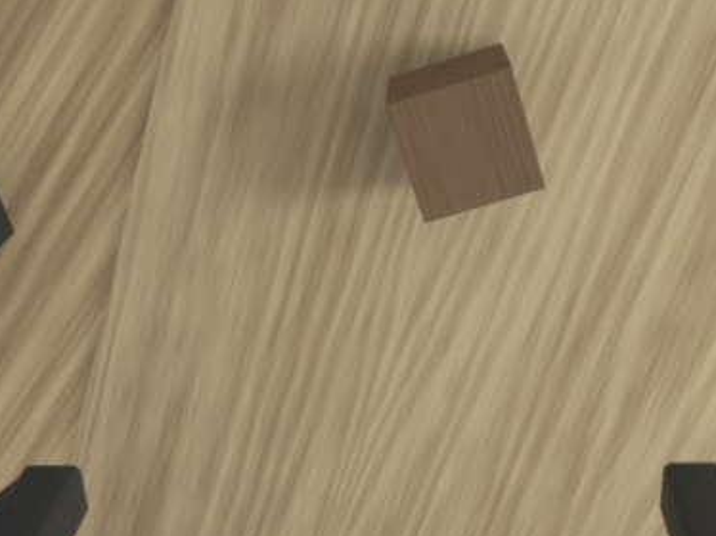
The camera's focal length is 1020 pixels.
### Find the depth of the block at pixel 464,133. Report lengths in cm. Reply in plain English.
About 34cm from the camera.

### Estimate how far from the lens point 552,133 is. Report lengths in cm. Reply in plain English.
It's 38cm away.

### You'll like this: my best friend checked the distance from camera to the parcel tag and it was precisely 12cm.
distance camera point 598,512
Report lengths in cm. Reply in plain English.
About 44cm from the camera.

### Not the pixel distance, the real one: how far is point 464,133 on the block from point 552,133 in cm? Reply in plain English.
6cm

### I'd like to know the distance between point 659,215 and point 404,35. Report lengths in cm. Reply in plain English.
That's roughly 12cm.

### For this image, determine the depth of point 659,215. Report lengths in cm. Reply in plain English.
39cm from the camera.

